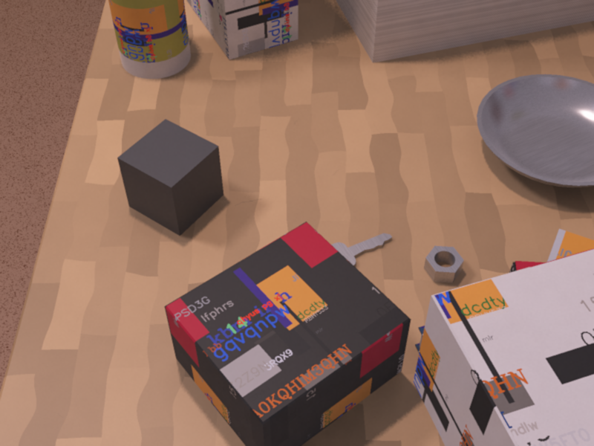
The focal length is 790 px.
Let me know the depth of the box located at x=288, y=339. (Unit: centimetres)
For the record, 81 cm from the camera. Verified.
81 cm
